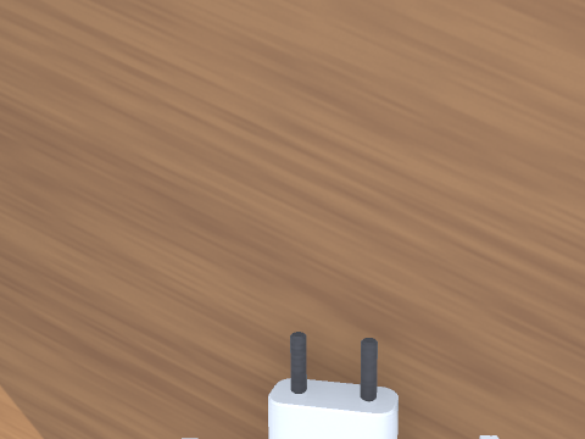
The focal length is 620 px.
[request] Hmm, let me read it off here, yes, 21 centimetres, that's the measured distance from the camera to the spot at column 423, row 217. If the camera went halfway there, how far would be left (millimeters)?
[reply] Going by the figure you gave, it's 105 mm.
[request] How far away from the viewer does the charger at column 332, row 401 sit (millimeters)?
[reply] That's 215 mm.
